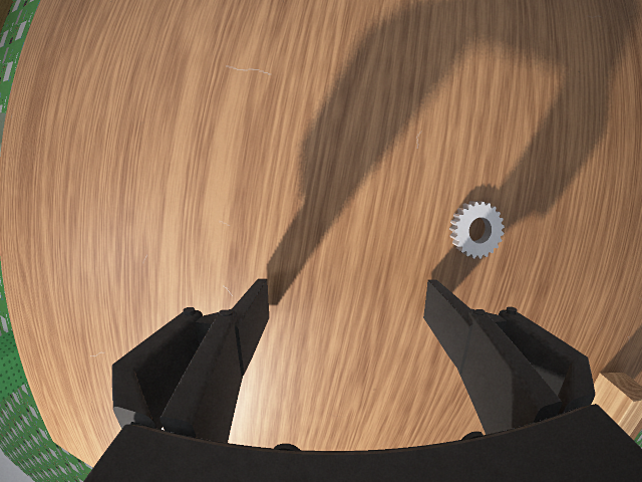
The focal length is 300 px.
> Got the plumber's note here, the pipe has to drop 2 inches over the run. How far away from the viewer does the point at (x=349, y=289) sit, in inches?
6.1 inches
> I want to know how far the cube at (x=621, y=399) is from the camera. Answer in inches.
4.9 inches
